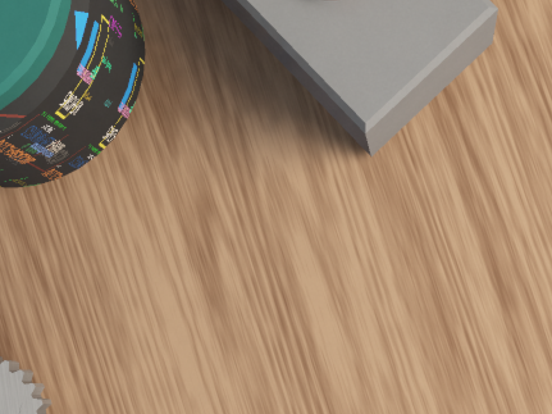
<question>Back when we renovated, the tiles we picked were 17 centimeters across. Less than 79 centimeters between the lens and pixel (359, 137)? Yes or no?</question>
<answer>Yes</answer>
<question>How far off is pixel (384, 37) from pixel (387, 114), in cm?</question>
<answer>2</answer>
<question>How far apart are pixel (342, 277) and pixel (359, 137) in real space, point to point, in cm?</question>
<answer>5</answer>
